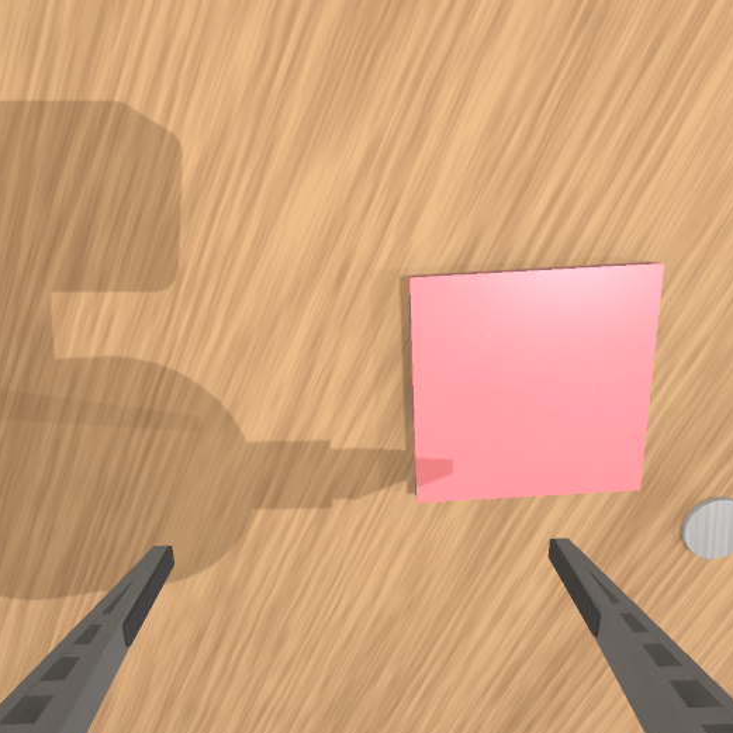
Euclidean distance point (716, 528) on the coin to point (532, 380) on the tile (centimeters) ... 8.8
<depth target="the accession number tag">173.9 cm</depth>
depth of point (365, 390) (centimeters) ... 15.5
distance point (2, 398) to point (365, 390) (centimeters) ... 11.3
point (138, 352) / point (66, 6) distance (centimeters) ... 9.1
